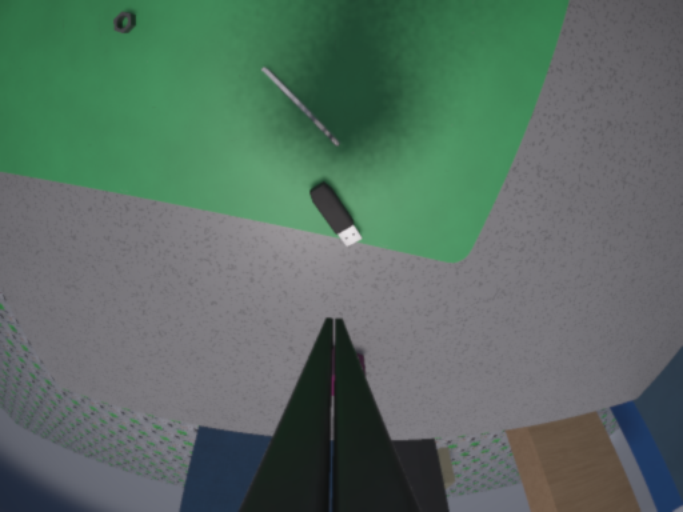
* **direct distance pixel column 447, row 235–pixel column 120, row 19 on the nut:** 10.2 in
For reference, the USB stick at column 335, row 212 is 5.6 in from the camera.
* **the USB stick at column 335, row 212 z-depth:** 5.6 in
